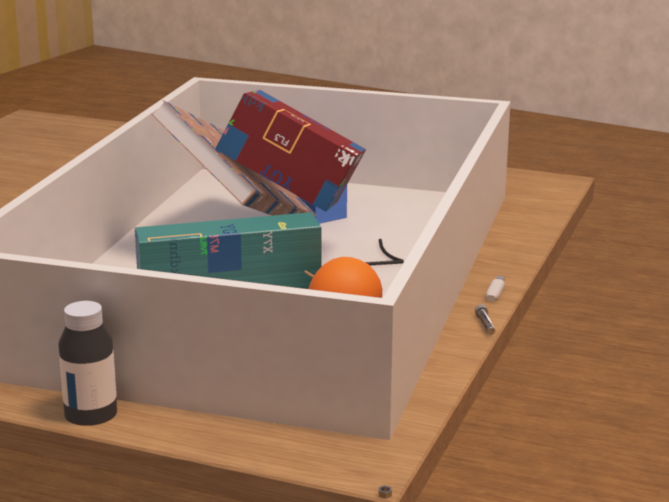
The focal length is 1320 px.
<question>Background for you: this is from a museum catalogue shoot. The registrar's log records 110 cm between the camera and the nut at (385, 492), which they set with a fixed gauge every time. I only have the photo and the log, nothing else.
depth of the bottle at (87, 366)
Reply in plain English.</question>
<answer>It's 118.8 cm away.</answer>
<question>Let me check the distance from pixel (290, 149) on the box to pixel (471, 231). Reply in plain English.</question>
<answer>Straight line: 23.4 cm.</answer>
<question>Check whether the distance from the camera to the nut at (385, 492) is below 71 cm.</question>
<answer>no</answer>
